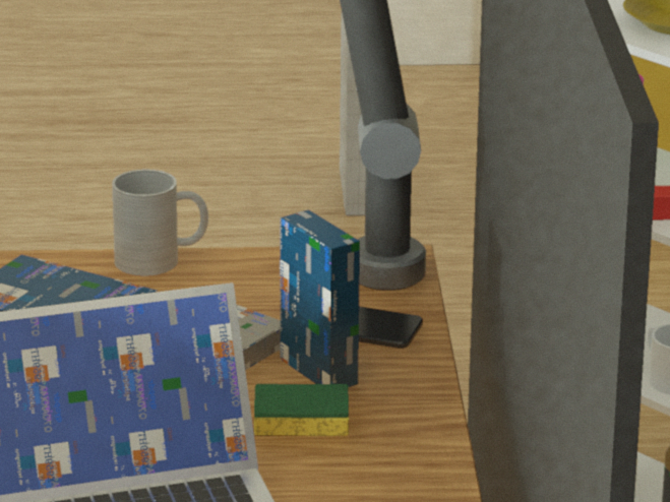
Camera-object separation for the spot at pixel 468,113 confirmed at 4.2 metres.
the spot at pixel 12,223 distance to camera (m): 3.8
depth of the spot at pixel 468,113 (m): 4.2
